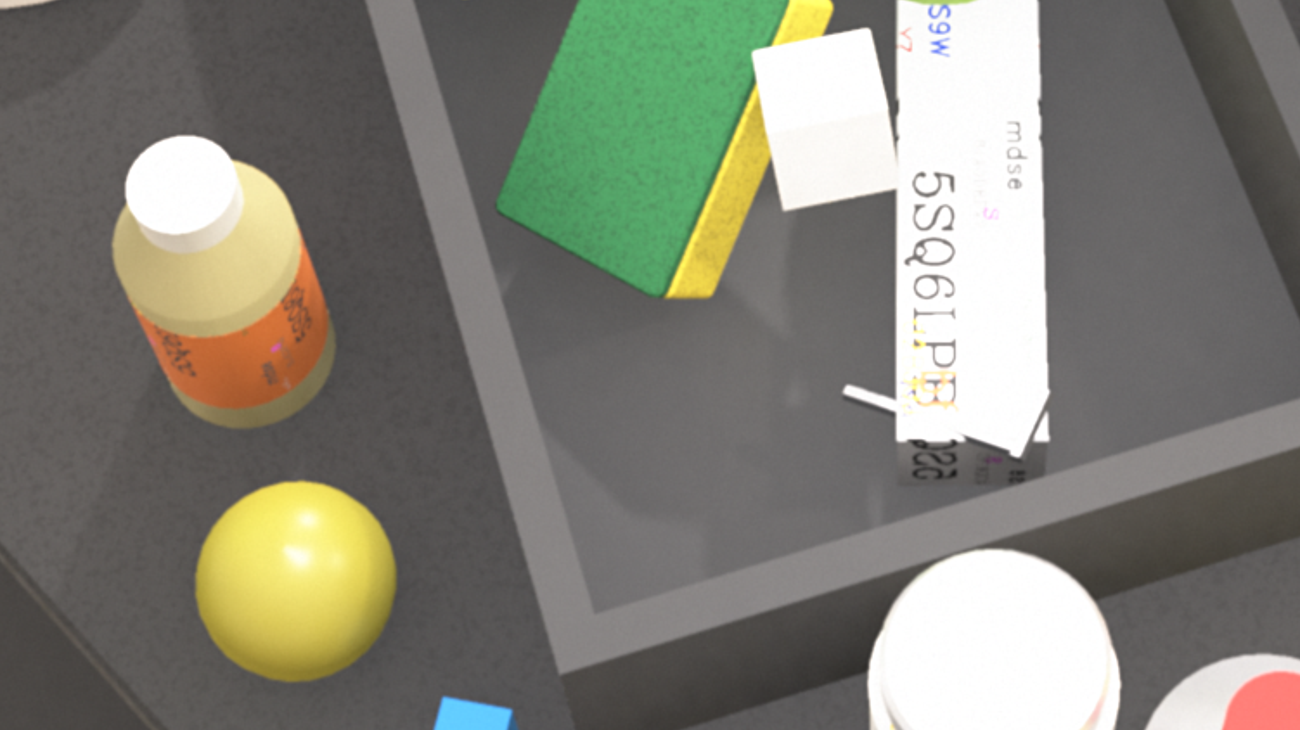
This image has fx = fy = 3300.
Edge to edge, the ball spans 6 centimetres.
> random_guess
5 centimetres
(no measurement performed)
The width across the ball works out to 6 centimetres.
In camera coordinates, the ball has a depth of 92 centimetres.
